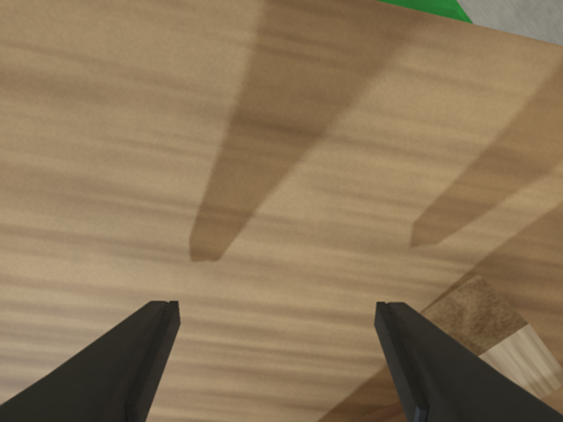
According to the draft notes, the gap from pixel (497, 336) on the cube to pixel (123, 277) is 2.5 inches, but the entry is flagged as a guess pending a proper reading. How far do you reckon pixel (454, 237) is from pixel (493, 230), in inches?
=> Close to 0.4 inches.
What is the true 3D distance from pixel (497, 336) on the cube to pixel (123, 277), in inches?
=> Approximately 3.5 inches.
